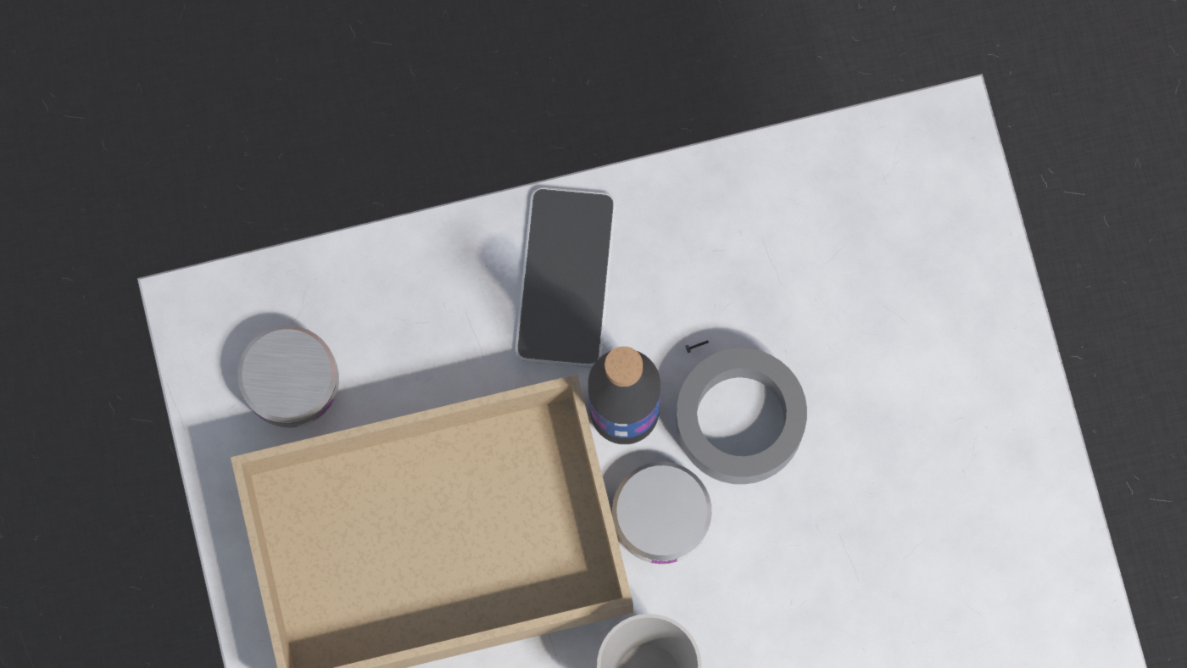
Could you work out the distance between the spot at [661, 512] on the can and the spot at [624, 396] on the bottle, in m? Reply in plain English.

Roughly 0.16 m.

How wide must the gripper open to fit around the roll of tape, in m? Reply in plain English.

It measures about 0.11 m.

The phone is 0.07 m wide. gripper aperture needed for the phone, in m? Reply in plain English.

Using the given value, 0.07 m.

